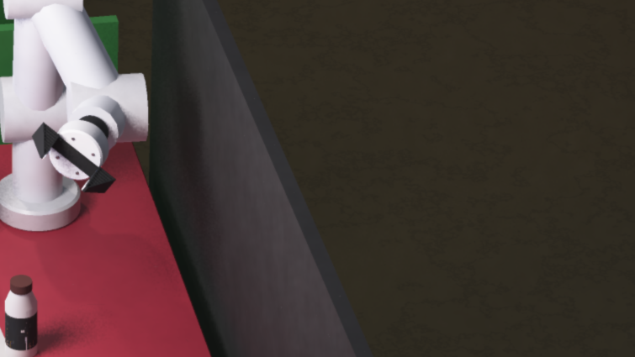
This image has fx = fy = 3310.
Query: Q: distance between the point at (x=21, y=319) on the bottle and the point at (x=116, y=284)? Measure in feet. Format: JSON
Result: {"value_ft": 0.8}
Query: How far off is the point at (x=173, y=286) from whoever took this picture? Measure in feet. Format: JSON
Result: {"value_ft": 15.3}
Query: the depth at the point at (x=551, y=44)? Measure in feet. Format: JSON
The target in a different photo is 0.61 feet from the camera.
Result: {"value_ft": 22.9}
